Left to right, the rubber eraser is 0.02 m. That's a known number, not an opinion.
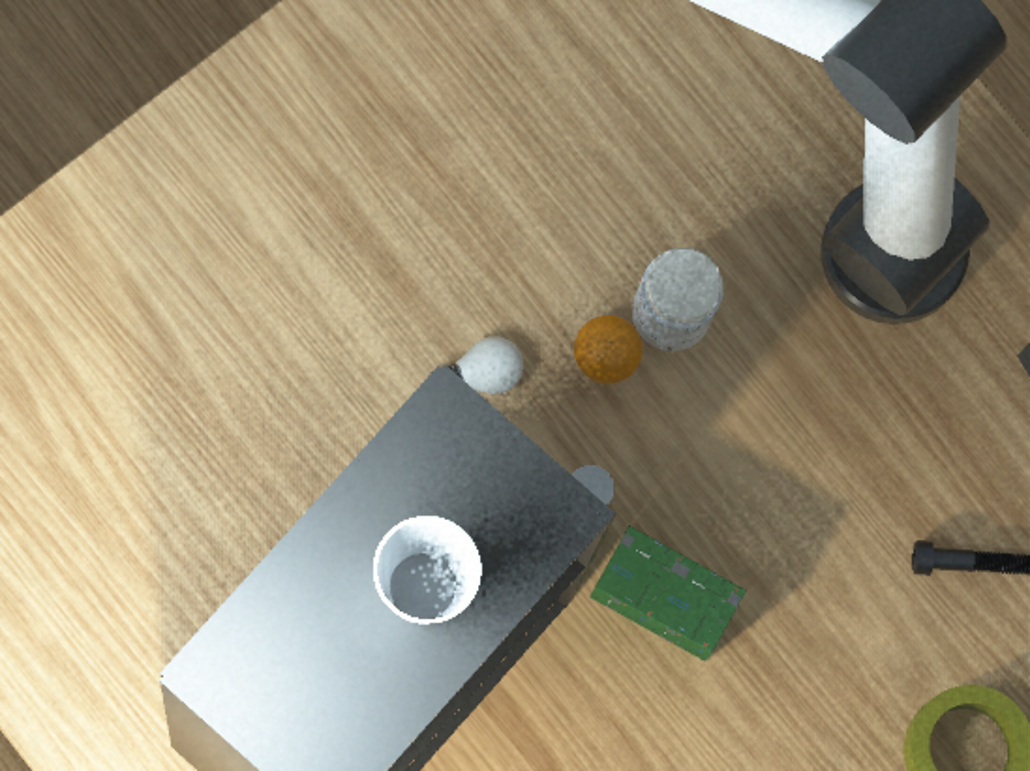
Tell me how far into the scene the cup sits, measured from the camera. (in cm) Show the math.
Real size ≈ 8.1 cm
Edges: (374, 569), (479, 569)
Size in pixels = 479 - 374 = 105 px
Focal length ≈ 4710 px
Distance = focal length × real size / size in pixels = 4710 × 8.1 / 105 = 363.3 cm
